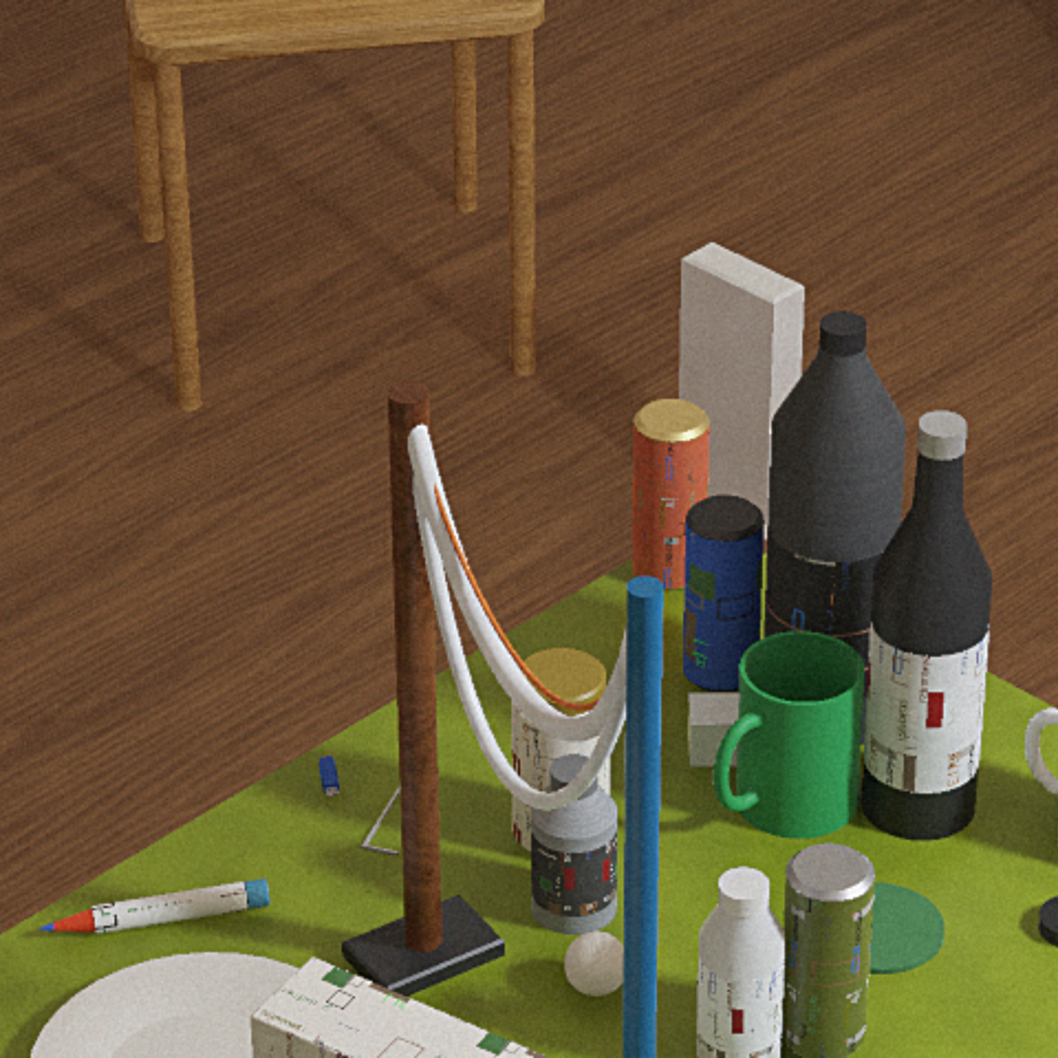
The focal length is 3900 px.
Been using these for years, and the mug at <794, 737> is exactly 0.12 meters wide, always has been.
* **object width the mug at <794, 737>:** 0.12 meters.
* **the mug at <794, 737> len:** 0.18 meters.
